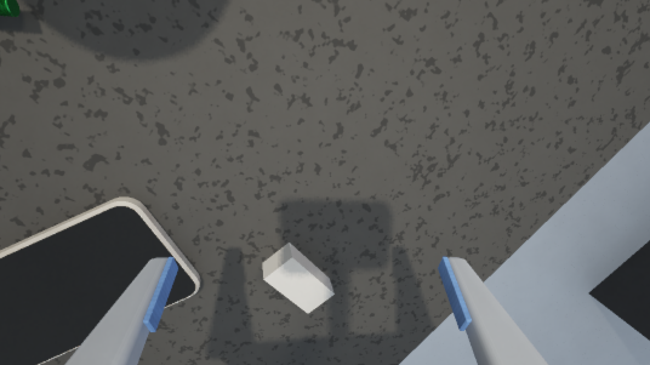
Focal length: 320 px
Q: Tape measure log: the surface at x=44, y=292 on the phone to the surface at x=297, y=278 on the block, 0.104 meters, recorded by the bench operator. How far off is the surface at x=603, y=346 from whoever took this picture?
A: Around 1.432 meters.
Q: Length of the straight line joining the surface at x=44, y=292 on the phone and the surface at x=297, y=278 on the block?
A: 0.104 meters.
